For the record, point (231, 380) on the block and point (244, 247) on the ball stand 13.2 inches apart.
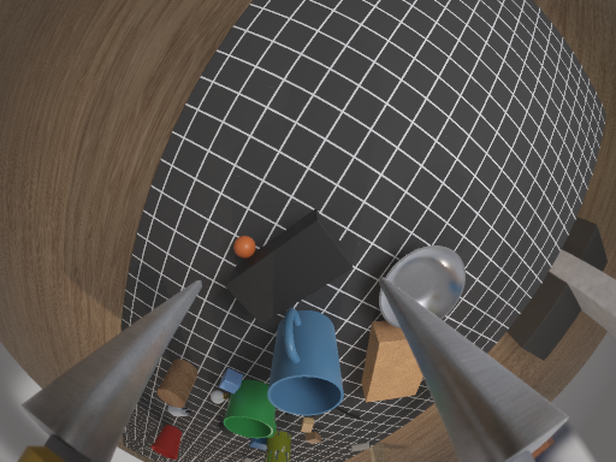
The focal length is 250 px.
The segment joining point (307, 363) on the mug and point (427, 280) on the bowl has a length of 10.5 inches.
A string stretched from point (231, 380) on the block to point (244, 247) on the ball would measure 13.2 inches.
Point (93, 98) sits 40.8 inches from the camera.
